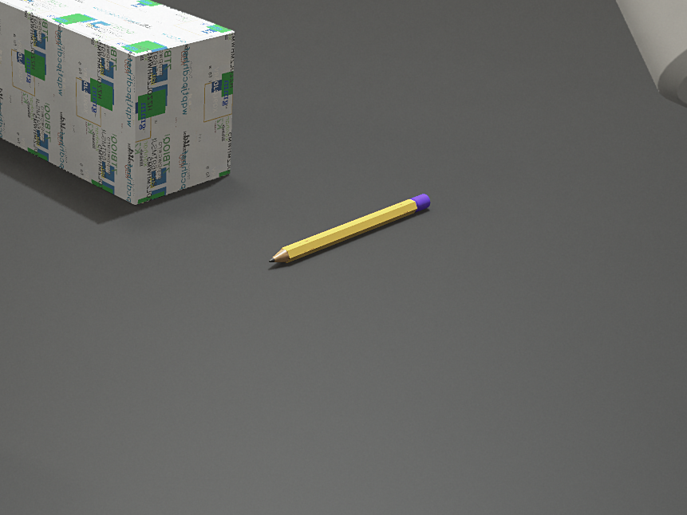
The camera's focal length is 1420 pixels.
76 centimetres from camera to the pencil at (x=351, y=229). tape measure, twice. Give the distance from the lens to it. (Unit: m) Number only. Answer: 0.76
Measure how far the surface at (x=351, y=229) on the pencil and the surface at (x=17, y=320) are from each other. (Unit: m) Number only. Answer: 0.19
